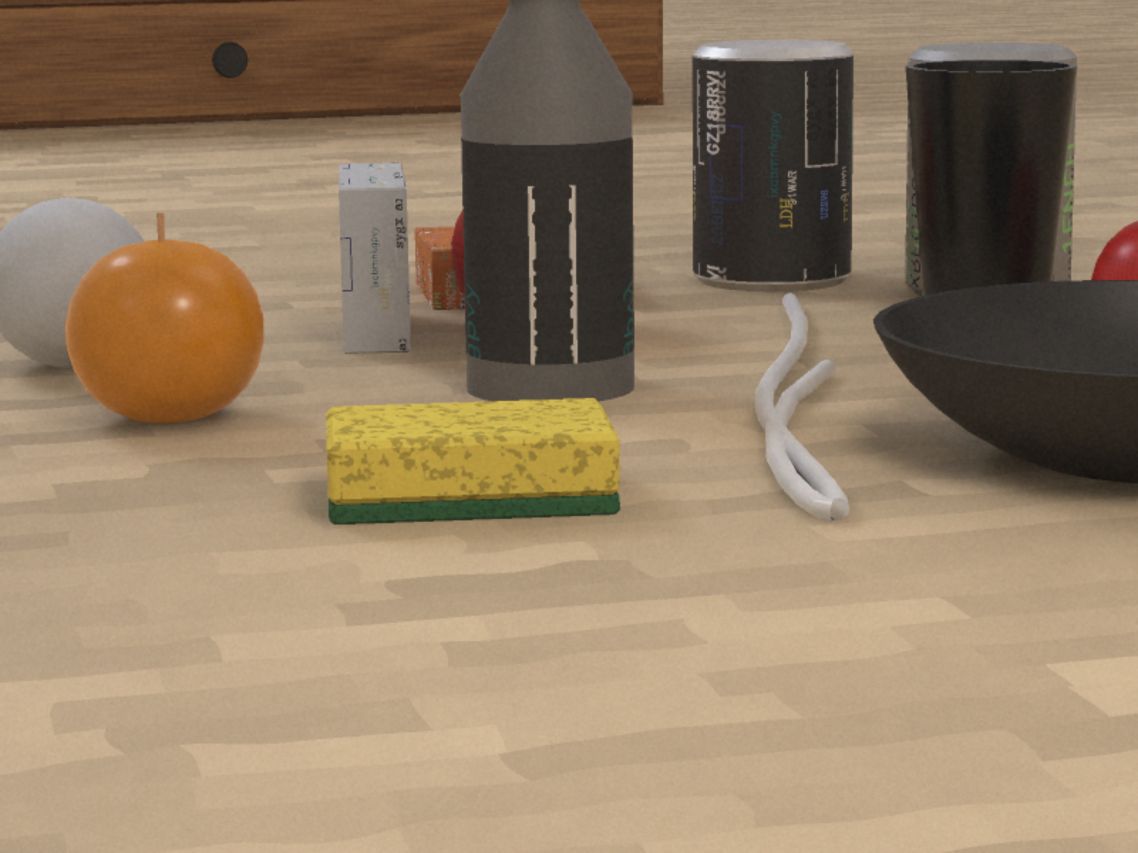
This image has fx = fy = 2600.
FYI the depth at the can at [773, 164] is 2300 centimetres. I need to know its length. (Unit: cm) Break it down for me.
2300 centimetres can't be right, so I'll go by the picture.
Depth ≈ 118.0 cm
Opposite edges: (773, 40), (773, 290)
Apparent span = 290 − 40 = 250 px
Actual span = depth × apparent span / focal length = 118.0 × 250 / 2600 = 11.3 cm
